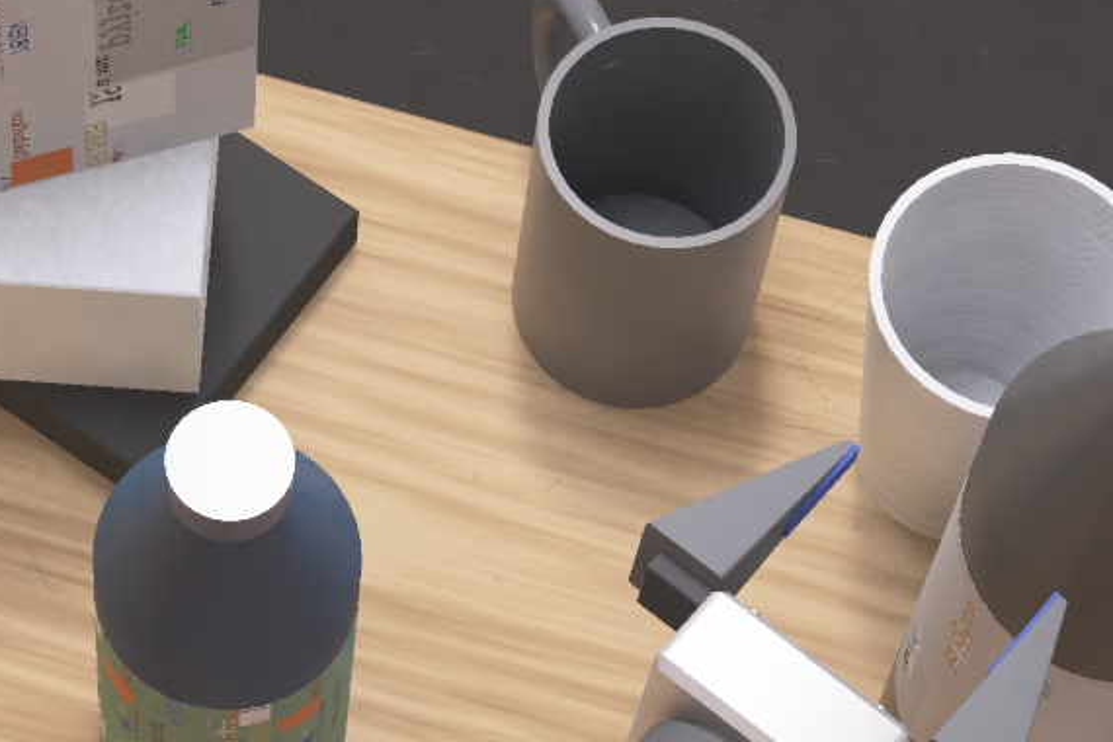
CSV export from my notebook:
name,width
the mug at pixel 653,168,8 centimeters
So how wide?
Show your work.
Real size ~ 8.0 cm (as stated)
There's nothing to calculate: the width is 8.0 cm.
